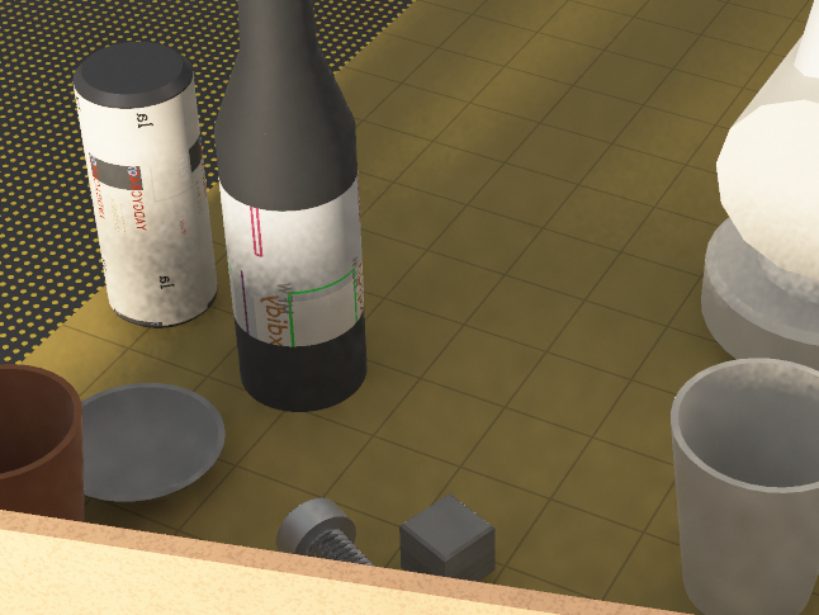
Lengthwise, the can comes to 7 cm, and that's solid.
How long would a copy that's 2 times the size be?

14 cm

